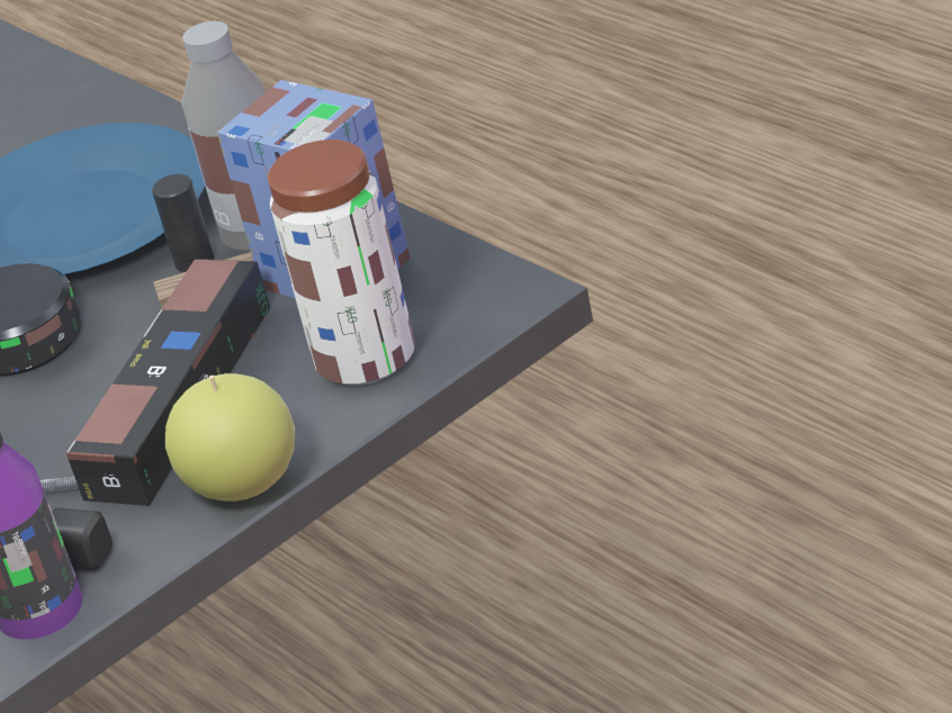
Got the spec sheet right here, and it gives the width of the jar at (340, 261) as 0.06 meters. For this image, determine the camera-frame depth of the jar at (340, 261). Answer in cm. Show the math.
Actual span = 6.0 cm (your figure)
Opposite edges: (290, 275), (391, 249)
Apparent span = sqrt((391 - 290)^2 + (275 - 249)^2) = 104 px
Focal length: about 2420 px
Depth = focal length * actual span / apparent span = 2420 * 6.0 / 104 = 139.6 cm
